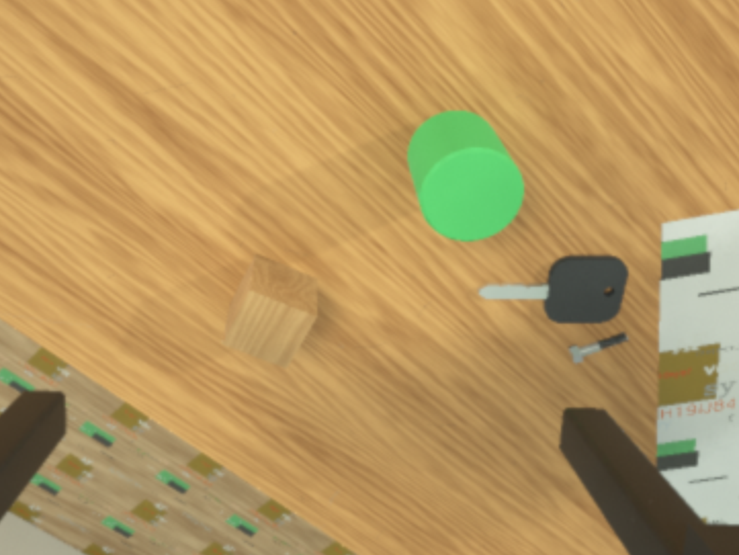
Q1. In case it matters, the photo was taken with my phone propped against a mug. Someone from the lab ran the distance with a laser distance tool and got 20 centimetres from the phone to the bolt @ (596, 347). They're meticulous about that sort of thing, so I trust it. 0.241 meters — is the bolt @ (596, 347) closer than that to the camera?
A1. Yep.

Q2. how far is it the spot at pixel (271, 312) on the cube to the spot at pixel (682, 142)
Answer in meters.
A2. 0.106 meters.

